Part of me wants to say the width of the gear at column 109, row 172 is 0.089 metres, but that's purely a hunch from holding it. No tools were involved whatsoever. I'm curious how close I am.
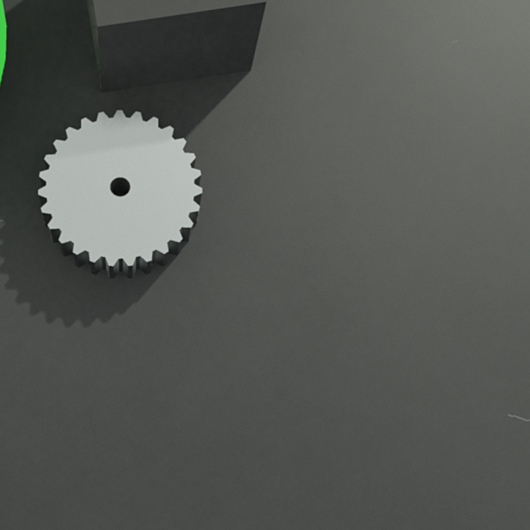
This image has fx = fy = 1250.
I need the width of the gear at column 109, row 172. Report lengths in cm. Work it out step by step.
Distance ≈ 41.0 cm
Opposite edges: (38, 194), (201, 194)
Size in pixels = 201 − 38 = 163 px
Real size = distance × size in pixels ÷ focal length = 41.0 × 163 ÷ 1250 = 5.3 cm
